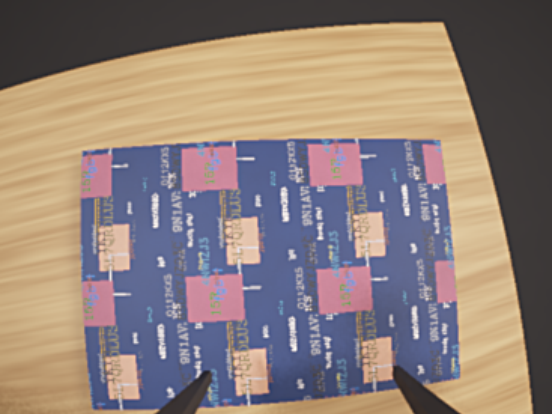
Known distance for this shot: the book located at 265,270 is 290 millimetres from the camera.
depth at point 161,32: 1416 millimetres
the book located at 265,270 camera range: 290 millimetres
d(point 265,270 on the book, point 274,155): 78 millimetres
